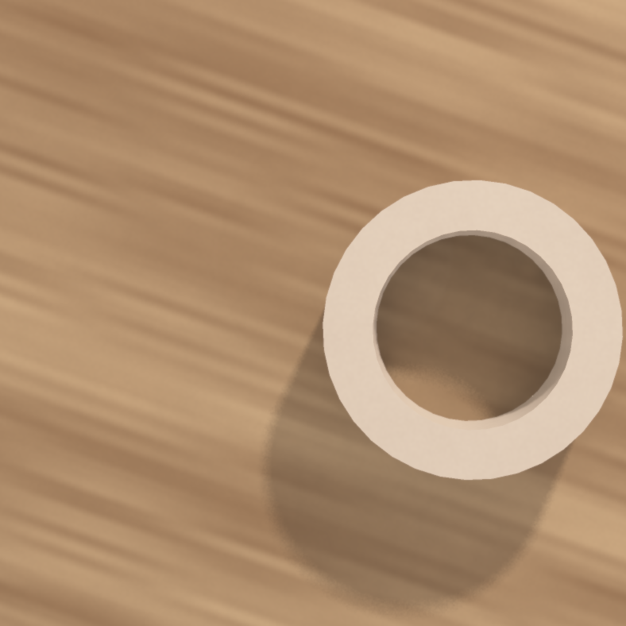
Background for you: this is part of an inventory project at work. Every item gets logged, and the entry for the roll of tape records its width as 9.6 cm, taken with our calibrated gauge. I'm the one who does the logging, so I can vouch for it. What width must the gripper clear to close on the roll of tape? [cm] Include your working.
Real span ≈ 9.6 cm (given)
No estimate is needed, so the answer is 9.6 cm.
